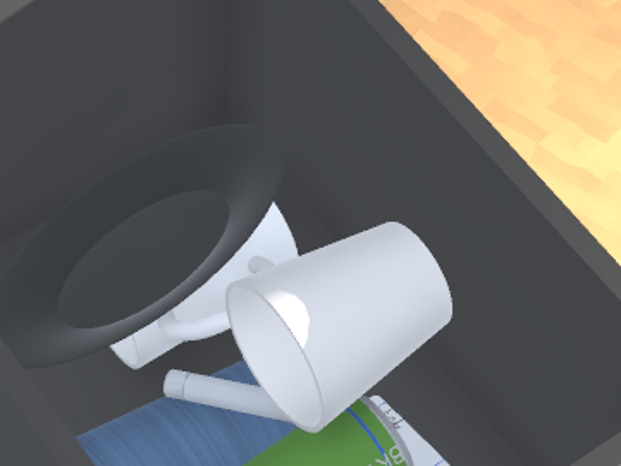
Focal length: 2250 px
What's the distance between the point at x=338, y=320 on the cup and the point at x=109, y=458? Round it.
6 inches
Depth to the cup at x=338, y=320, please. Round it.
40 inches
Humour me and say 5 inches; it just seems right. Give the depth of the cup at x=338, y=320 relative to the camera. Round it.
40 inches
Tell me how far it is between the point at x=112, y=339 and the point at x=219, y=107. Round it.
10 inches
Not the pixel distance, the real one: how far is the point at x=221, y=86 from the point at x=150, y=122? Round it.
2 inches
